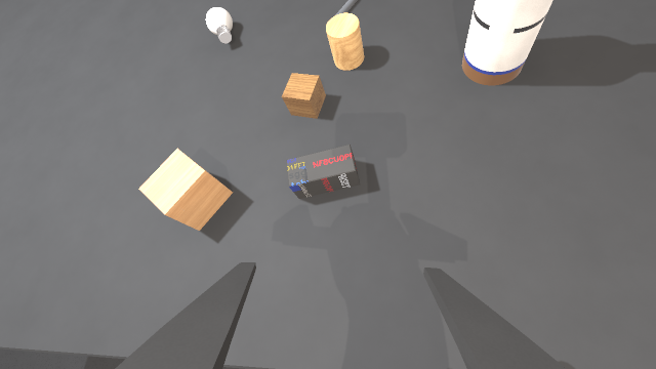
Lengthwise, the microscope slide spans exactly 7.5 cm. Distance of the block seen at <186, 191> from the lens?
It's roughly 28.5 cm from the lens.
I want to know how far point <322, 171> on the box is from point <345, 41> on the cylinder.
I'd say 14.9 cm.
